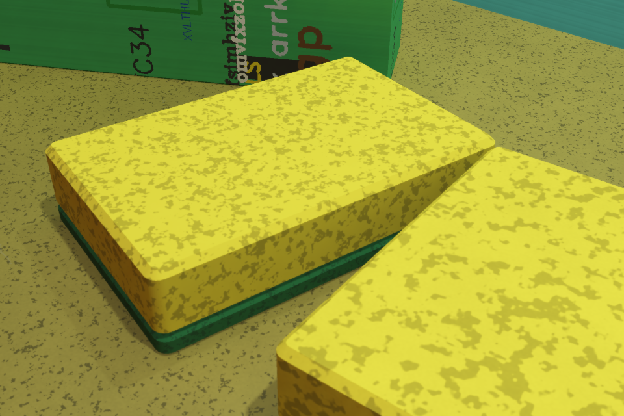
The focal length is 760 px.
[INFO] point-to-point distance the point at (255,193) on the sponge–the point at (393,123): 0.056 m
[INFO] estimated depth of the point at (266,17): 0.294 m
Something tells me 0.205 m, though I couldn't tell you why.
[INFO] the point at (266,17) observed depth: 0.294 m
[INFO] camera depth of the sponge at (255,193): 0.202 m
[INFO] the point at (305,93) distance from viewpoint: 0.25 m
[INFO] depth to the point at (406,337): 0.155 m
